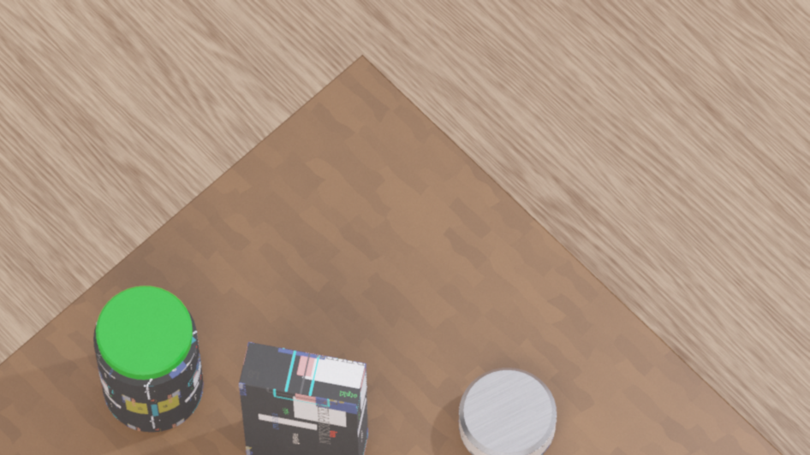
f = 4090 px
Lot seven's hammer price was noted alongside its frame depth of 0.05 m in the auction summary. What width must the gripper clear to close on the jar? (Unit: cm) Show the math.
Distance ≈ 351.4 cm
Opposite edges: (97, 366), (198, 352)
Apparent span = √((198 − 97)² + (366 − 352)²) = 102 px
True span = distance × apparent span / focal length = 351.4 × 102 / 4090 = 8.8 cm
